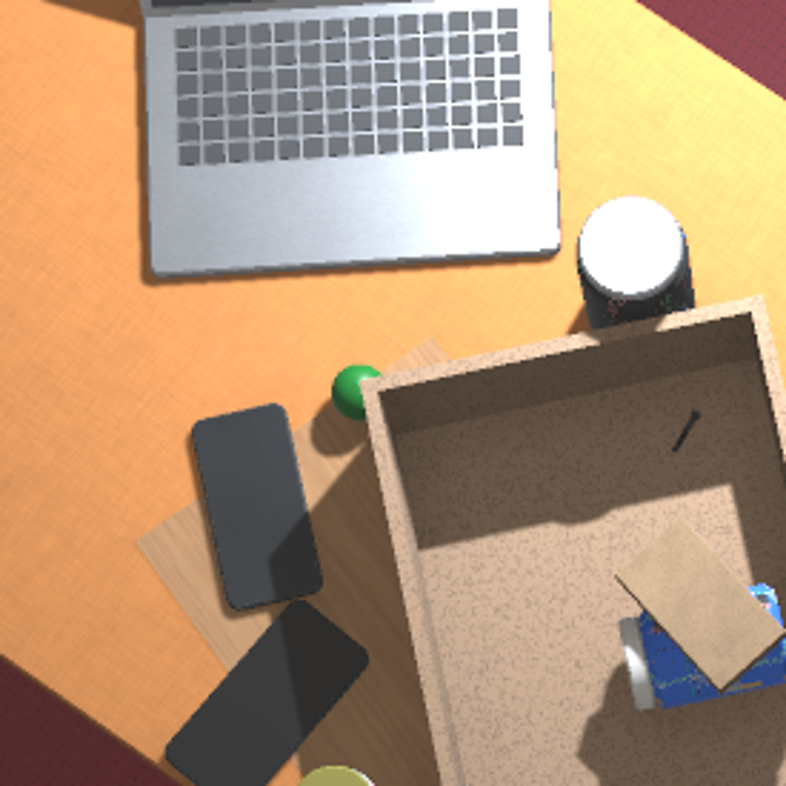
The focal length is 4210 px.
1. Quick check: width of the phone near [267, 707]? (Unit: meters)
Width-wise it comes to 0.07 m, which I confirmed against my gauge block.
0.07 m
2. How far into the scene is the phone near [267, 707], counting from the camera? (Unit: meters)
2.98 m
